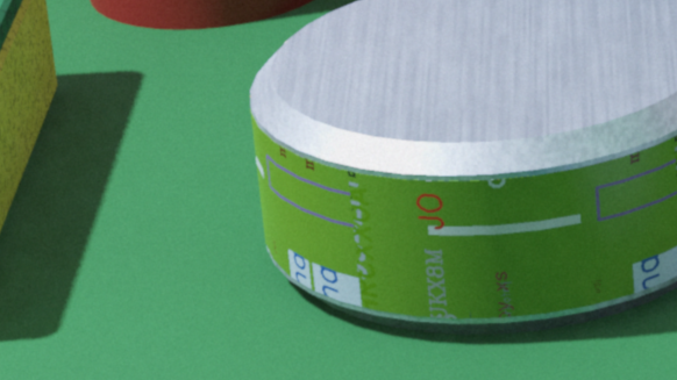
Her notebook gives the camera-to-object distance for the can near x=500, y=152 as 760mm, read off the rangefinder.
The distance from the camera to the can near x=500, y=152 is 760mm.
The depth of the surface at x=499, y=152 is 760mm.
